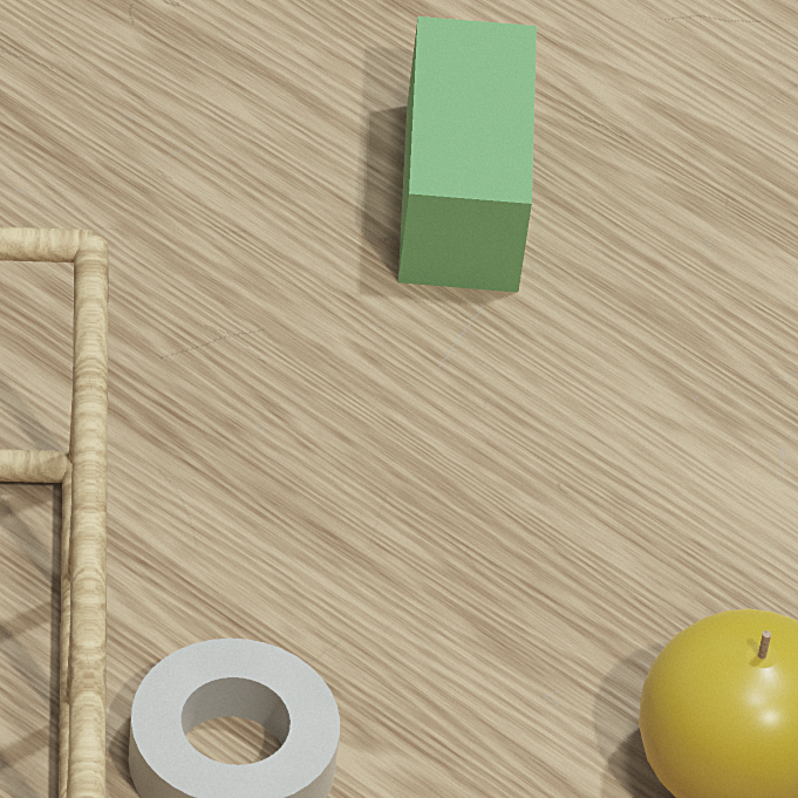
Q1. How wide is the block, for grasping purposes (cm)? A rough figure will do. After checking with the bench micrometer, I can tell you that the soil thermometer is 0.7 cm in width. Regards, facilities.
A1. 4 cm

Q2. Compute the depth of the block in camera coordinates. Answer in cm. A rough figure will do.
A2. 162 cm

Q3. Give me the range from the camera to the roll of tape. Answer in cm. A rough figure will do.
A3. 151 cm

